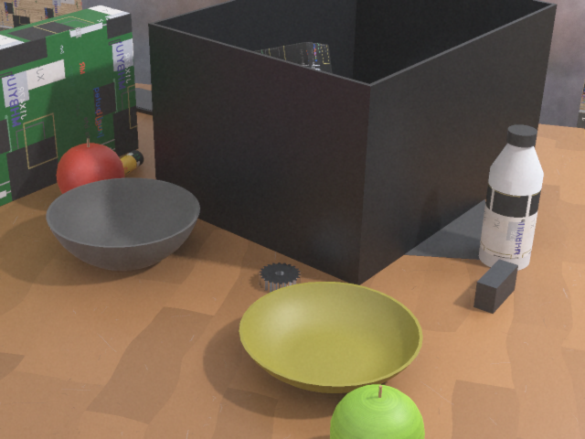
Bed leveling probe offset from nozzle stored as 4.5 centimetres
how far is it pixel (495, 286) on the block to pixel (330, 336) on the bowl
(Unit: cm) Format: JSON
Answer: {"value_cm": 17}
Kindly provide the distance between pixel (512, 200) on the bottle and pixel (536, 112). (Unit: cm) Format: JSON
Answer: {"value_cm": 28}
